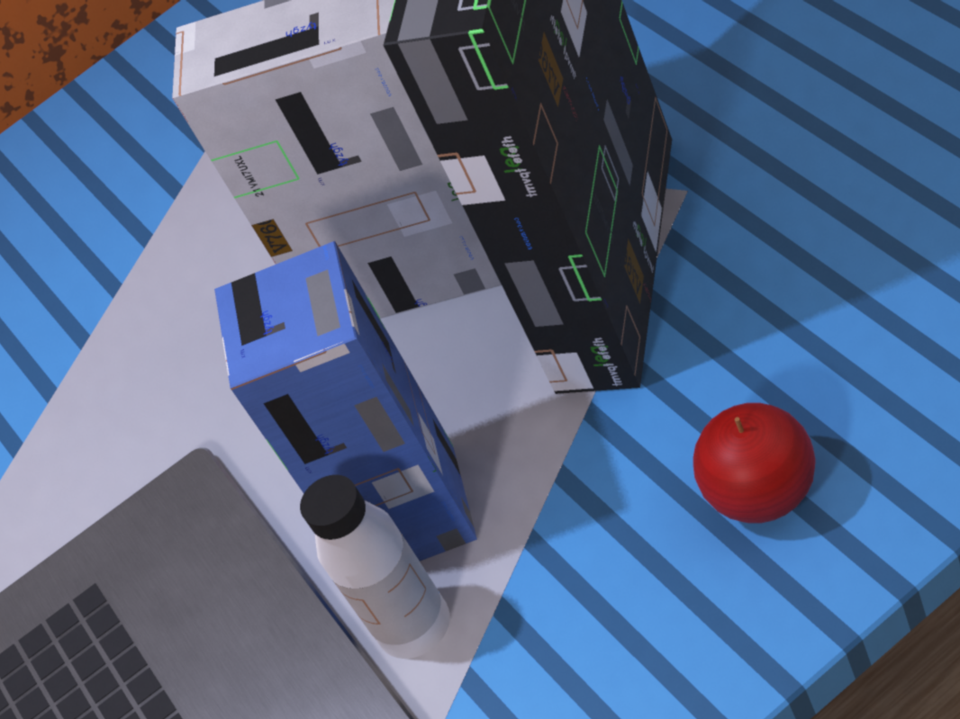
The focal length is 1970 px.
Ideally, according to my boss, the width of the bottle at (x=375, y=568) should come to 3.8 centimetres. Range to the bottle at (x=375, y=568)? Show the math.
Physical size: about 4.1 cm
Edge pixels: (339, 588), (407, 542)
Size in pixels = sqrt((407 - 339)^2 + (588 - 542)^2) = 82 px
Distance from the camera = focal length * physical size / size in pixels = 1970 * 4.1 / 82 = 98.5 cm
